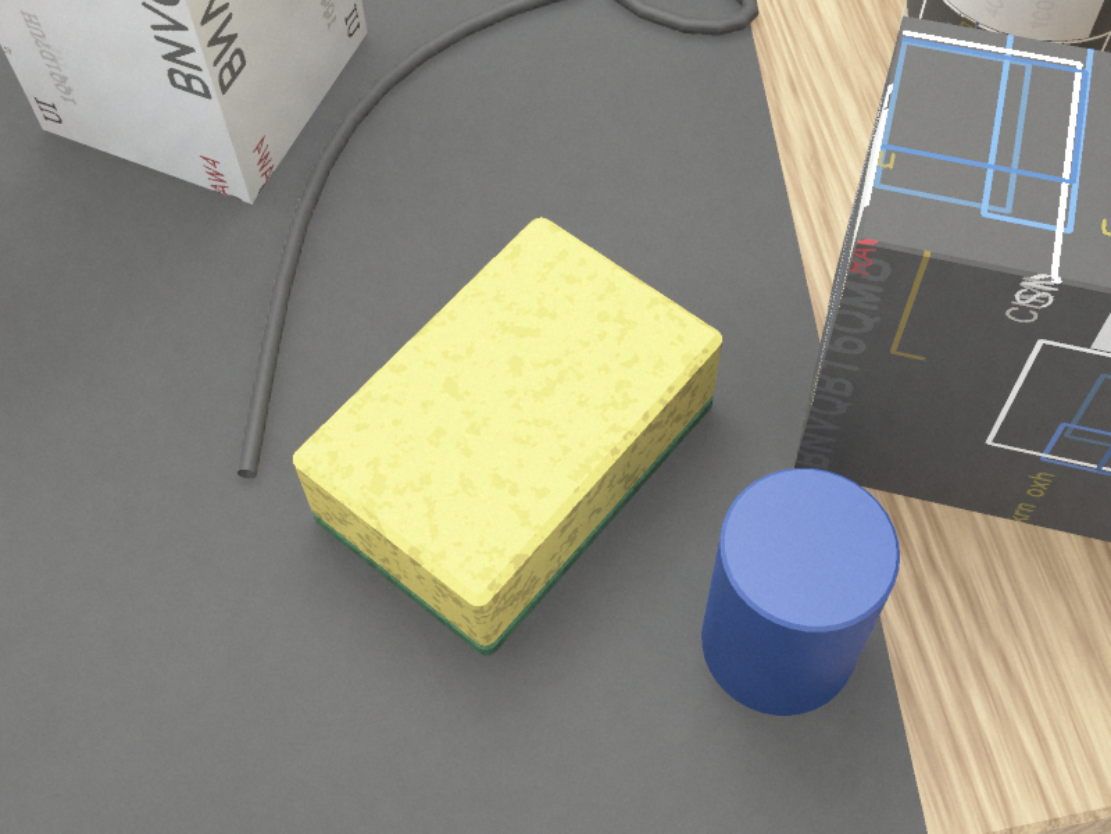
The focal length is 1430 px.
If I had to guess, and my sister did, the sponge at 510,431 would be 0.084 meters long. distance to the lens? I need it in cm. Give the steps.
Physical size ≈ 9.6 cm
Edges: (378, 572), (636, 279)
Apparent size = √((636 - 378)² + (572 - 279)²) = 390 px
Distance from the camera = focal length × physical size / apparent size = 1430 × 9.6 / 390 = 35.2 cm
